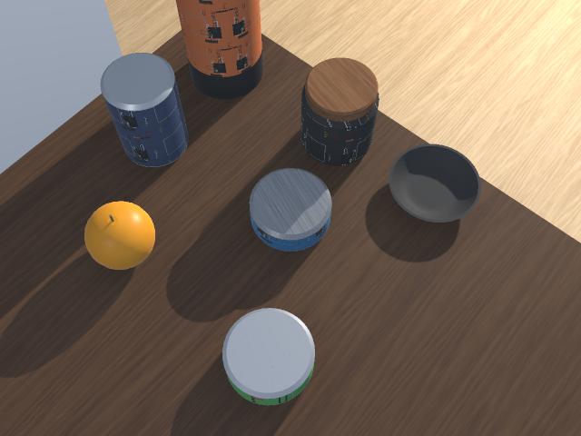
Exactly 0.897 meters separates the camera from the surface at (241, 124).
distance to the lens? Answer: 0.897 meters
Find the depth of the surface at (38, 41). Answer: roughly 1.241 meters
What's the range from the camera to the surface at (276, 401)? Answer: roughly 0.703 meters
